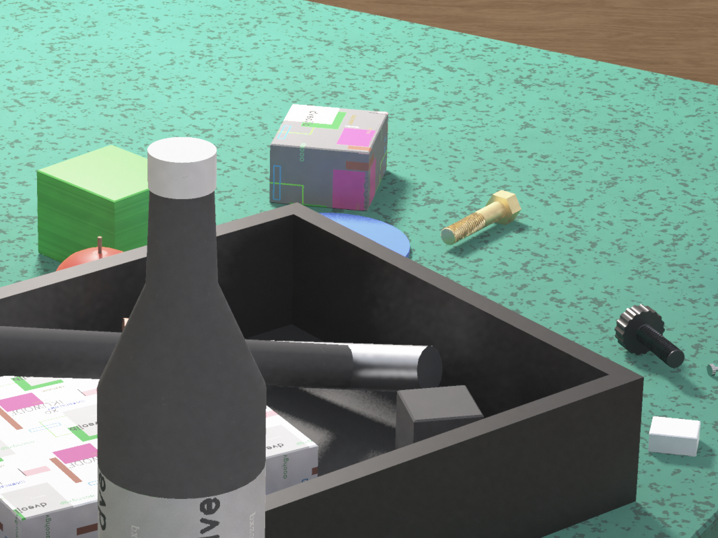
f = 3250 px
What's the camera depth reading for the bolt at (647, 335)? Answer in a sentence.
I'd say 6.3 feet.
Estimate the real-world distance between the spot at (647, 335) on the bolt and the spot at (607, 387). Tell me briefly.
0.7 feet or so.
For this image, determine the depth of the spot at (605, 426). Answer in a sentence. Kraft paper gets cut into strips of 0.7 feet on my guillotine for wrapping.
I'd say 5.7 feet.
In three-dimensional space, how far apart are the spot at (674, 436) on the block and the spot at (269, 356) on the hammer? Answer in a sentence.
It comes to 0.8 feet.
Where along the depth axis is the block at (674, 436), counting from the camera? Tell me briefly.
Depth: 5.9 feet.
